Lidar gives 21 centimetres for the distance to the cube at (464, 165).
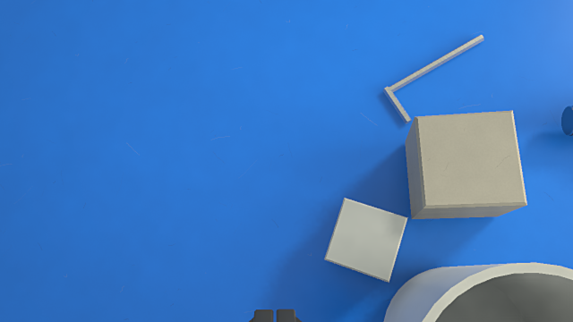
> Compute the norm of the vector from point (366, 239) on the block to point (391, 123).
I get 8.3 centimetres.
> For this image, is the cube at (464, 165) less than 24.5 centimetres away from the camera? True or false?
True
